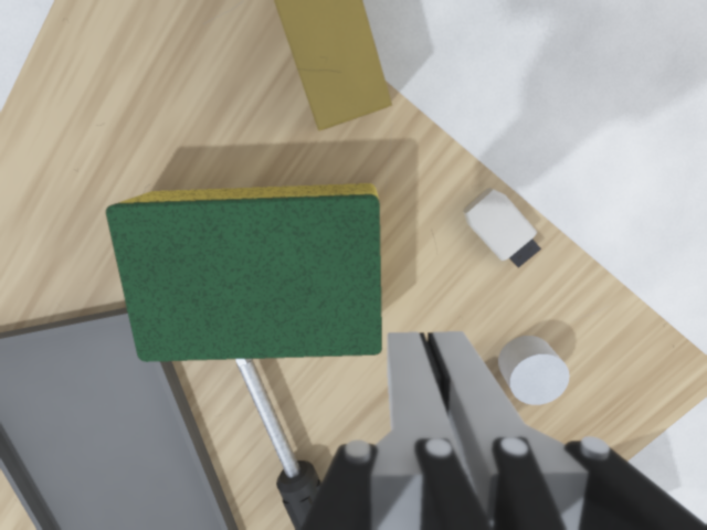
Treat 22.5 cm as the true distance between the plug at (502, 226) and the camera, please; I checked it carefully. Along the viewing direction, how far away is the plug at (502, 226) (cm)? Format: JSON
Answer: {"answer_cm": 22.5}
